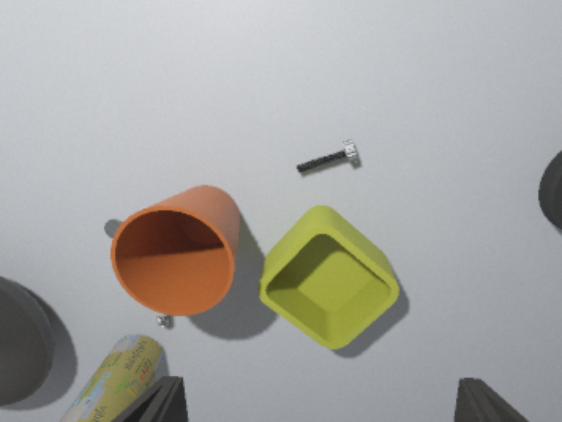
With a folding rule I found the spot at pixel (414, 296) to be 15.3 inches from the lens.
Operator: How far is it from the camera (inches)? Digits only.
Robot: 15.3
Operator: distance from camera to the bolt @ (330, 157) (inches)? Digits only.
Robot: 13.4
